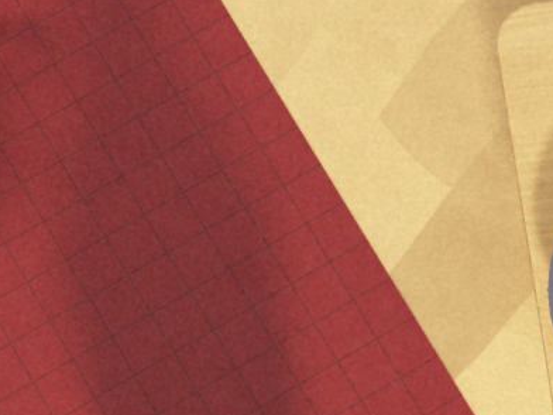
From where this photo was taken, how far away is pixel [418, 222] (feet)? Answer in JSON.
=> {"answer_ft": 4.7}
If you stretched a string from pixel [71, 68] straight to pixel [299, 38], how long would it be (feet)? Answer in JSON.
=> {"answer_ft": 0.3}
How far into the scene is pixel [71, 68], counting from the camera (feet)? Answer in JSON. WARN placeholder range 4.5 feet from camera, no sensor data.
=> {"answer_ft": 4.7}
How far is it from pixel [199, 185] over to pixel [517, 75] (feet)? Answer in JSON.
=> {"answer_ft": 0.6}
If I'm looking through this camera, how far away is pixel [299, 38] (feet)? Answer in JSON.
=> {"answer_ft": 4.8}
